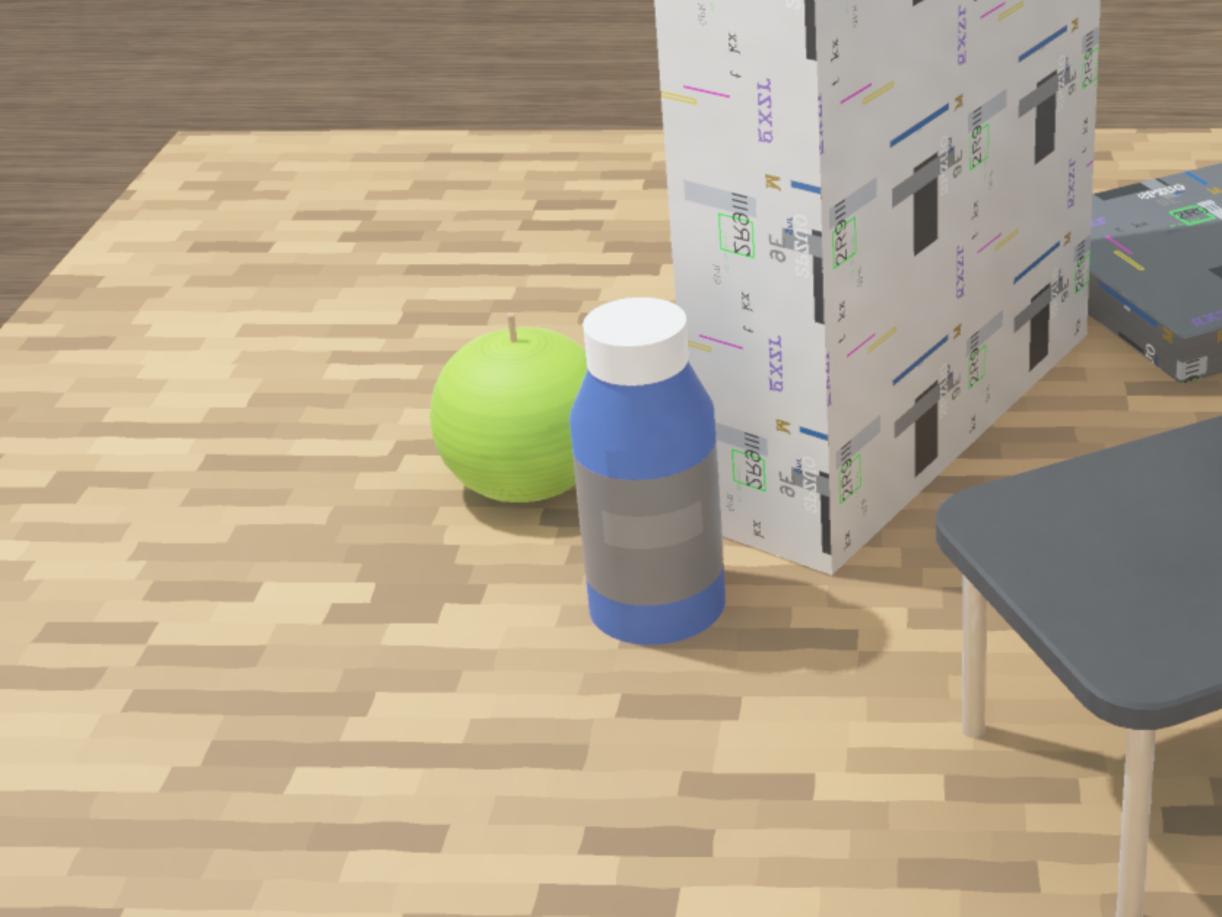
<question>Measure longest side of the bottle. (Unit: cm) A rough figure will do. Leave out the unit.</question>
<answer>11</answer>
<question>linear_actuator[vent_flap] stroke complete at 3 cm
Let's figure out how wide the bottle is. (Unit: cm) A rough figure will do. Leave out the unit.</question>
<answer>4</answer>
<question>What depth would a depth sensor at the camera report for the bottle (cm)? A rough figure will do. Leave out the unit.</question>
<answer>57</answer>
